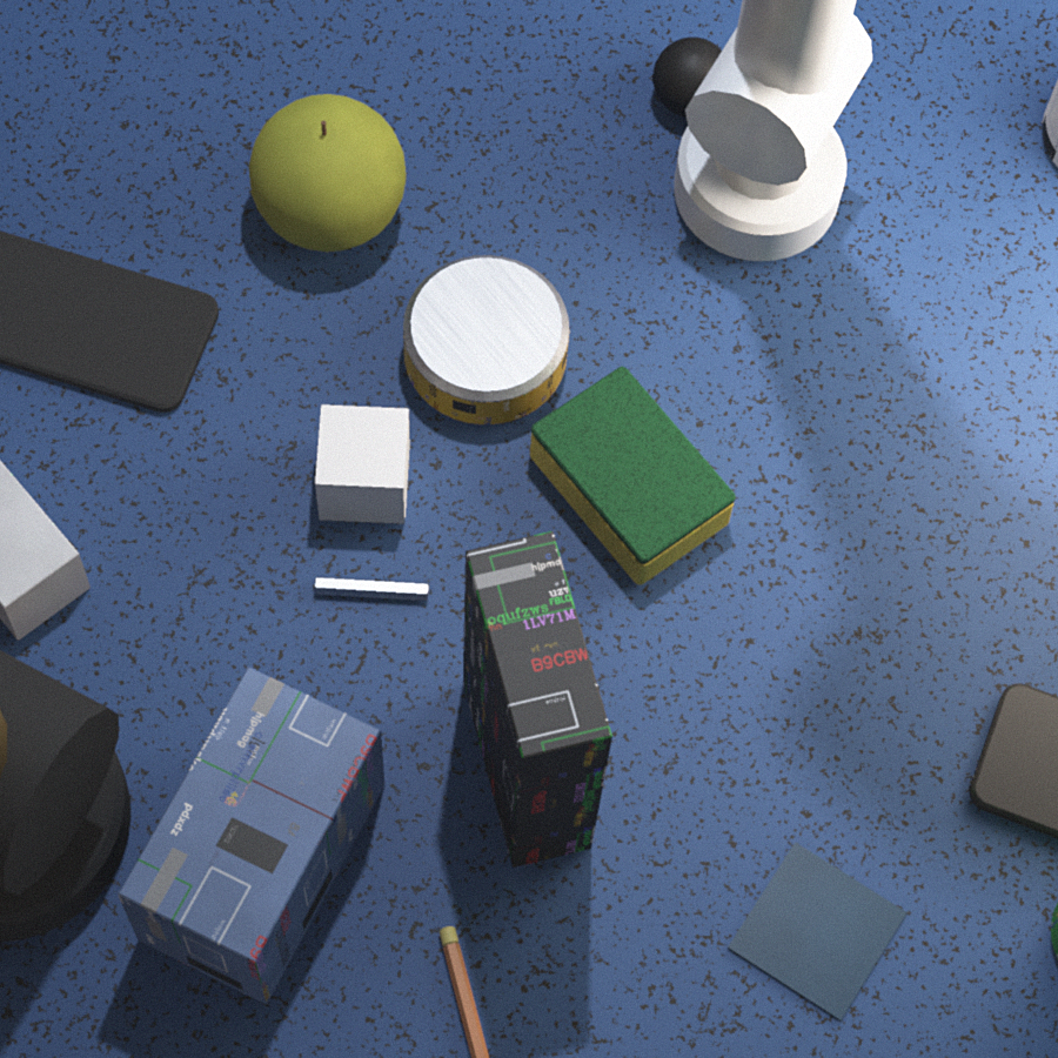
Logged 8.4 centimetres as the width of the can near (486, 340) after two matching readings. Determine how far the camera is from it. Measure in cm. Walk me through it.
Physical size = 8.4 cm (from the question)
Edges: (403, 340), (568, 340)
Size in the image = 568 - 403 = 165 px
Focal length ≈ 2480 px
Distance from the camera = focal length × physical size / size in the image = 2480 × 8.4 / 165 = 126.3 cm
